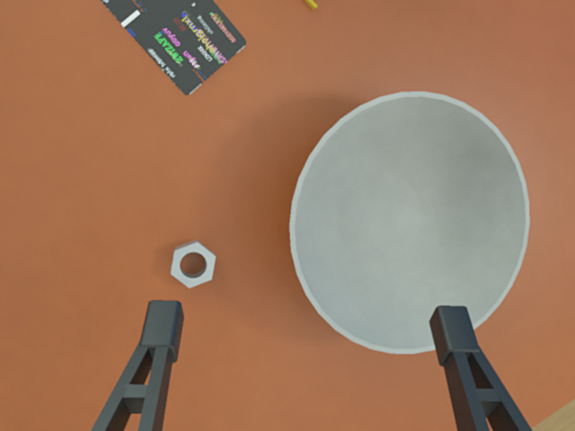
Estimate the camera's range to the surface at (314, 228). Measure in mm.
The depth is 318 mm.
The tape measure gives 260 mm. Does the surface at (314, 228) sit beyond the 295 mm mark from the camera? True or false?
false
